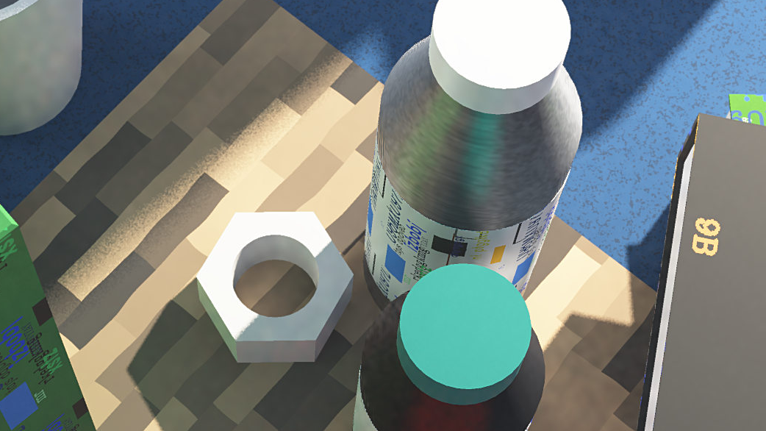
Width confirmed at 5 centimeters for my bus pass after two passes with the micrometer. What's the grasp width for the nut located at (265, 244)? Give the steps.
Distance from the camera ≈ 49.4 cm
Endpoints: (198, 288), (352, 285)
Span in pixels = sqrt((352 - 198)^2 + (288 - 285)^2) = 154 px
Focal length ≈ 1760 px
Physical span = distance from the camera * span in pixels / focal length = 49.4 * 154 / 1760 = 4.3 cm
